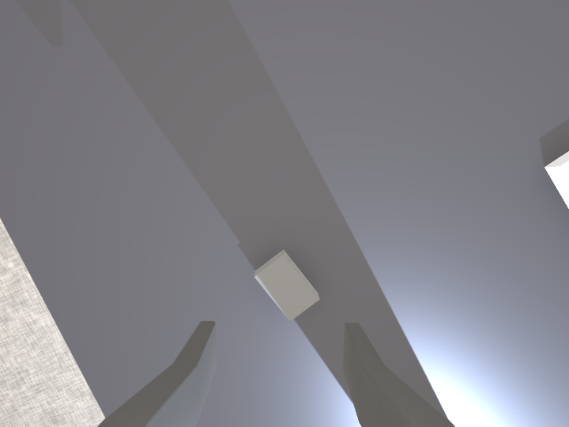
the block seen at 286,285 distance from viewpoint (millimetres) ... 227
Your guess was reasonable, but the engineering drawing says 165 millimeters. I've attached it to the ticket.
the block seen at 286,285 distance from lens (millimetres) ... 165
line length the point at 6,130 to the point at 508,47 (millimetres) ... 252
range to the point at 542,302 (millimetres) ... 178
